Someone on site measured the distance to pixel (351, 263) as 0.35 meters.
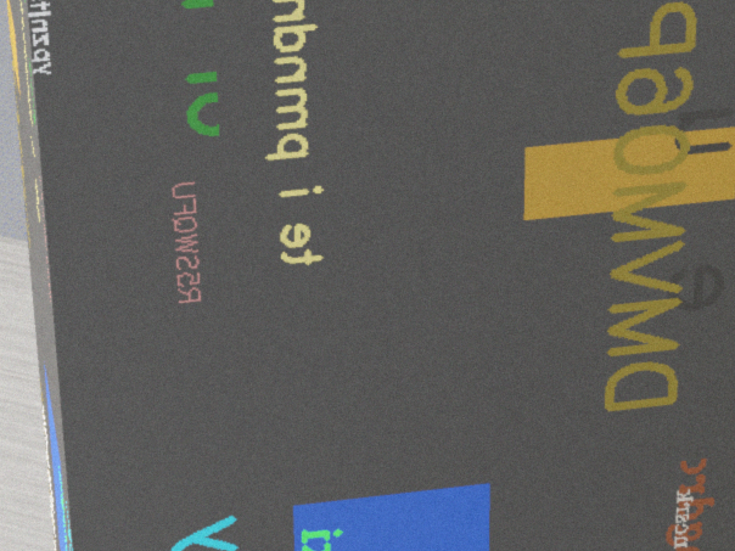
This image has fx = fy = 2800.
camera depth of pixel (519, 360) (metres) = 0.362
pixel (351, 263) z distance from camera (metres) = 0.35
